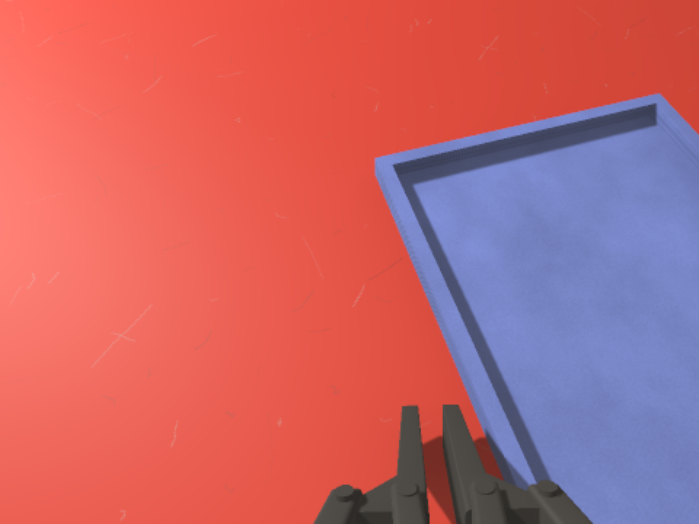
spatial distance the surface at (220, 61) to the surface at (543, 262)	8 in.
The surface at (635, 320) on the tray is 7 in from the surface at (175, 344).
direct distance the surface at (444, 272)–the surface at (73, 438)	6 in.
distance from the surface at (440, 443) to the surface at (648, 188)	6 in.
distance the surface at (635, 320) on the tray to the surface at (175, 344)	7 in.
